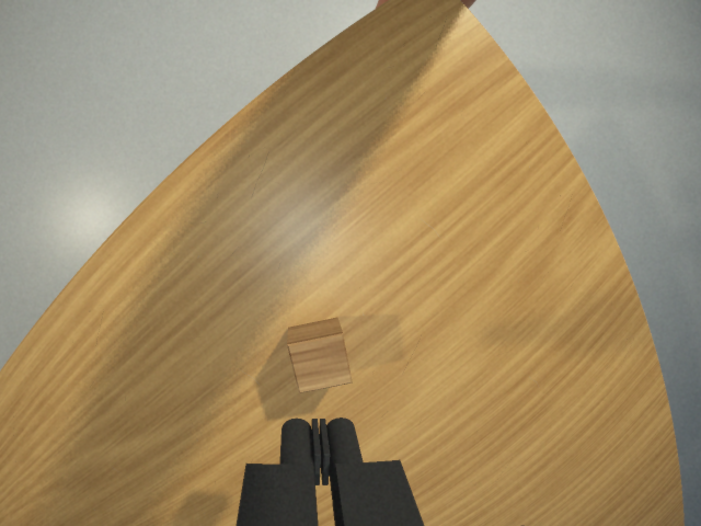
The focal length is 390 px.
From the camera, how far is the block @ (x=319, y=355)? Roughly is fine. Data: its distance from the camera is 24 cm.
24 cm
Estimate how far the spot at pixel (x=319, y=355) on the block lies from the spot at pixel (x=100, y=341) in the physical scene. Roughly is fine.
17 cm
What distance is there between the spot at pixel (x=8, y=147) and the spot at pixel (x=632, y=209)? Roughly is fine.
200 cm
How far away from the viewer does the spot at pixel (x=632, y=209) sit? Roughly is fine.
109 cm
